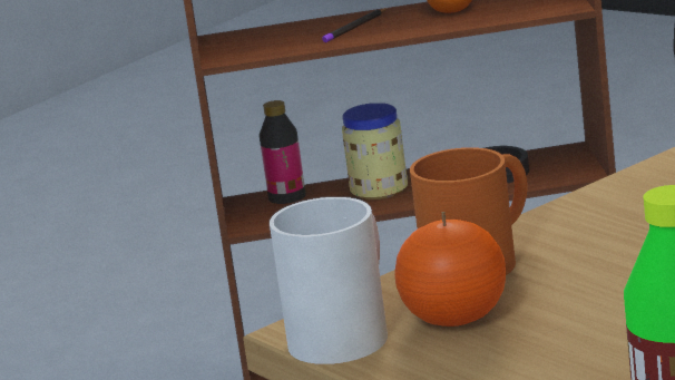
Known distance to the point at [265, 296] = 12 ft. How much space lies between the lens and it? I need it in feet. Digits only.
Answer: 12
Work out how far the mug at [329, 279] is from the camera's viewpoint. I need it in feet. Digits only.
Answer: 4.4
